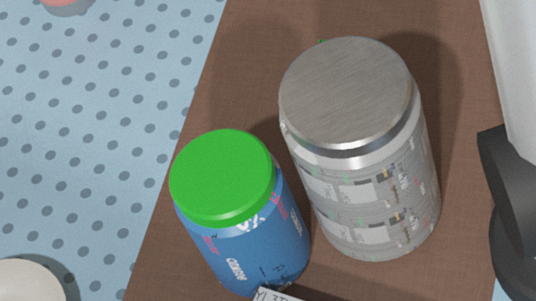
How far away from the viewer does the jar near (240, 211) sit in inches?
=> The jar near (240, 211) has a depth from the camera of 26.8 in.
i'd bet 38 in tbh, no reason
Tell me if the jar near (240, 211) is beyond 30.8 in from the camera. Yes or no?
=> No
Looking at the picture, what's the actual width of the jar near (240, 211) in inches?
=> The jar near (240, 211) measures 2.5 in across.
